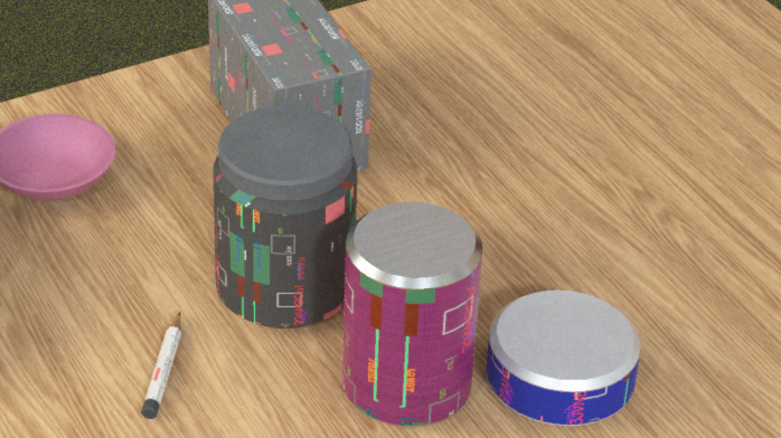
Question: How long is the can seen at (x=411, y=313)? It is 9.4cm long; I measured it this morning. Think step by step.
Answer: Actual size = 9.4 cm (as stated)
Answer: 9.4 cm
